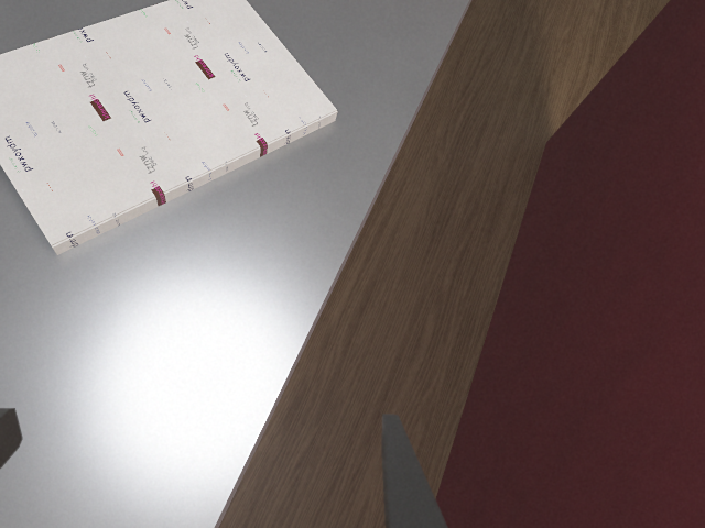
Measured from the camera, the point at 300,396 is 42 inches away.
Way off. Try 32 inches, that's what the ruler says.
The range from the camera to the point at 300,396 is 32 inches.
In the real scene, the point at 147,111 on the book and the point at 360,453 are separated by 26 inches, point to point.
